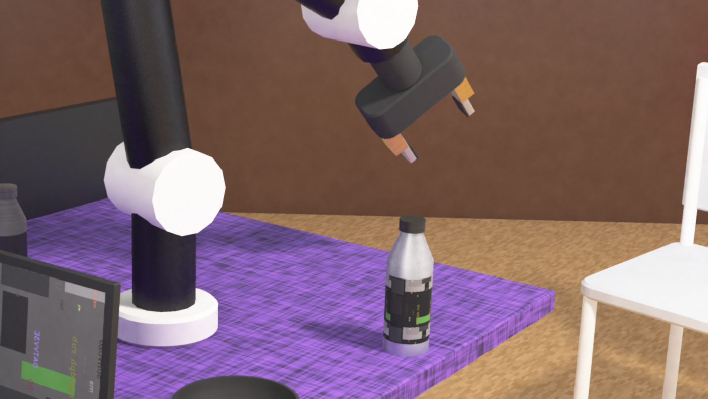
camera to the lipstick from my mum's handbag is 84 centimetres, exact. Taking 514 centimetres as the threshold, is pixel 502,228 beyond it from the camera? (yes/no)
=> no
